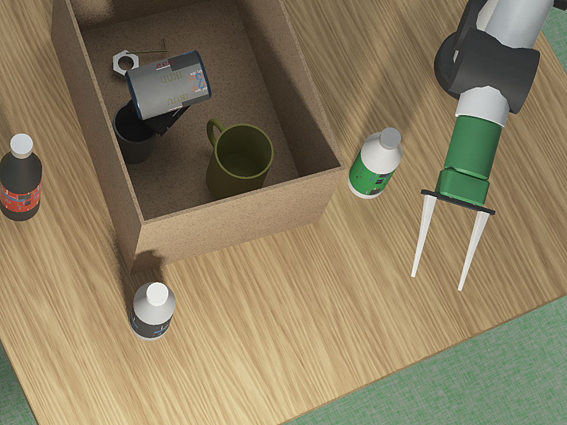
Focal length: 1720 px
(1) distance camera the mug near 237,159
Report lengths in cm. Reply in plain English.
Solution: The camera is 261 centimeters from the mug near 237,159.
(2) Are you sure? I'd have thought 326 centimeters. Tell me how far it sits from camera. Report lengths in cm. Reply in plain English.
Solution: Close to 261 centimeters.
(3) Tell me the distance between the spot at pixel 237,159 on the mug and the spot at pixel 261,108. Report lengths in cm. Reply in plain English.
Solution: Approximately 10 centimeters.
